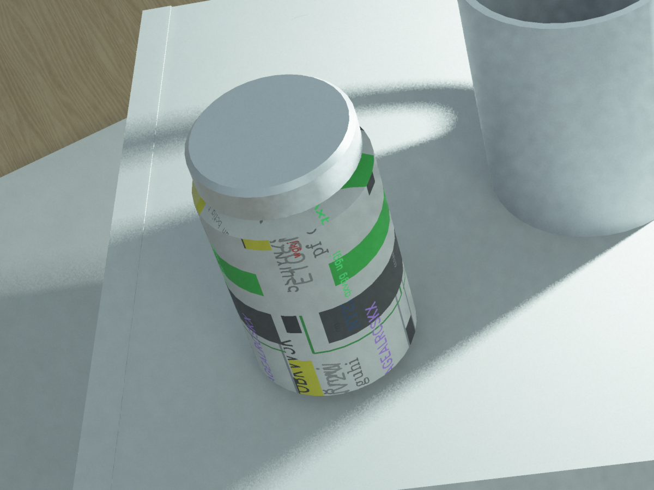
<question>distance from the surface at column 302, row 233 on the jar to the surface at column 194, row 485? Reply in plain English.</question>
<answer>I'd say 11.6 centimeters.</answer>
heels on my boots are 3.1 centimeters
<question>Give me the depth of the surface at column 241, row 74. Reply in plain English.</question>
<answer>It's roughly 70.1 centimeters from the lens.</answer>
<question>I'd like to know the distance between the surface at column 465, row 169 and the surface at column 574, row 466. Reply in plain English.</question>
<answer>15.9 centimeters</answer>
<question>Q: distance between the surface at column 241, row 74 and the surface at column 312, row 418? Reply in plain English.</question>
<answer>I'd say 21.3 centimeters.</answer>
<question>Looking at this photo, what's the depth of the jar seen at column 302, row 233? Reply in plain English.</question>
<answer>The camera is 48.7 centimeters from the jar seen at column 302, row 233.</answer>
